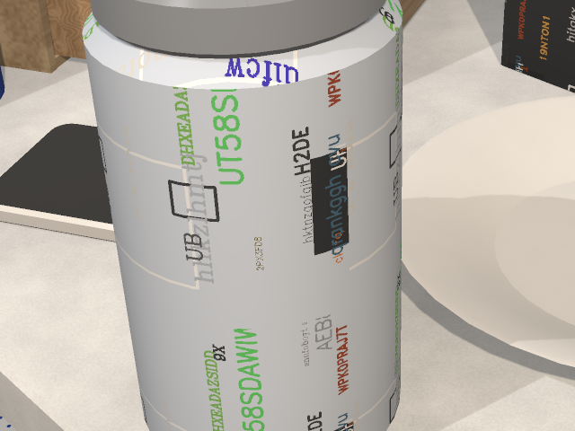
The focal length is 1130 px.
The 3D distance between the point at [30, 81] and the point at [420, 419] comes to 30 cm.
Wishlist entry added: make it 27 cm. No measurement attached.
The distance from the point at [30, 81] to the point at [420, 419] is 30 cm.
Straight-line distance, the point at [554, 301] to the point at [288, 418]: 12 cm.
